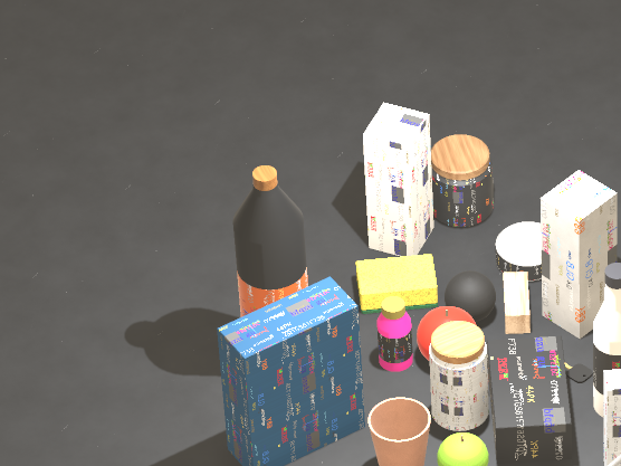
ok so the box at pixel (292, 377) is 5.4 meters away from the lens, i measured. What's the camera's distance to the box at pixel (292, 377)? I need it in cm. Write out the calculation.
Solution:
Depth = 540.0 cm (given)
Answer: 540.0 cm
